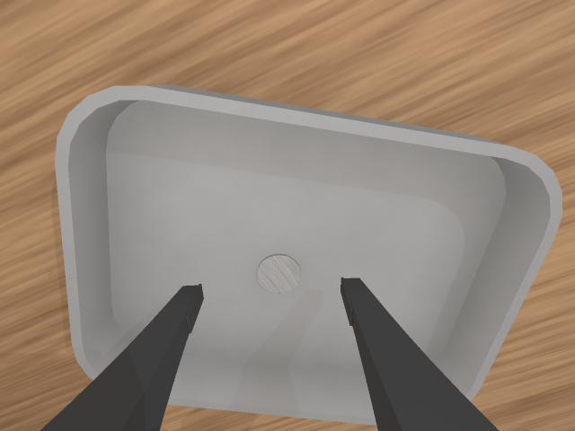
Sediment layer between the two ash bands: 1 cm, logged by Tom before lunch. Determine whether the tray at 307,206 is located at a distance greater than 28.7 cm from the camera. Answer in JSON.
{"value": false}
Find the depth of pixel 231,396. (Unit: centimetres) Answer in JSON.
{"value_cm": 18.3}
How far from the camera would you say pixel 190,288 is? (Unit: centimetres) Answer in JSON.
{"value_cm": 15.8}
